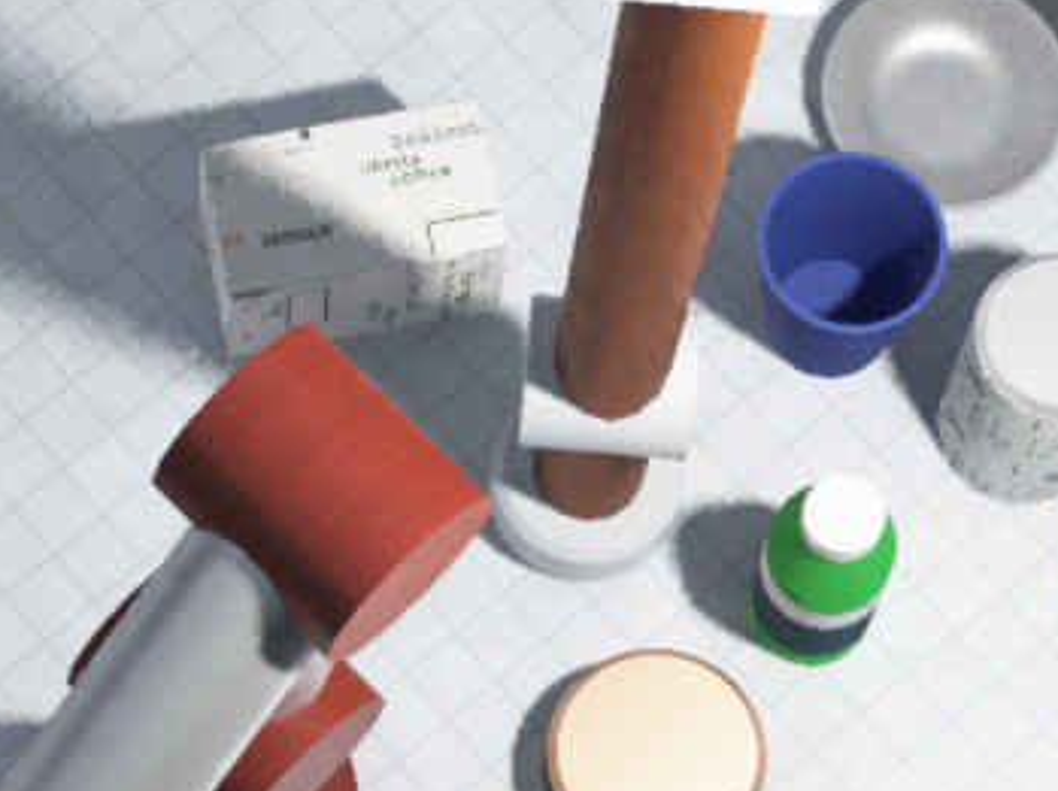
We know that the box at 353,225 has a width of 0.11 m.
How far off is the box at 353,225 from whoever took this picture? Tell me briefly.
That's 2.25 m.

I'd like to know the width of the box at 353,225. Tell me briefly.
0.11 m, as you mentioned.

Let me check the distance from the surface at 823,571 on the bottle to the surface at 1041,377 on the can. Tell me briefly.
It comes to 0.11 m.

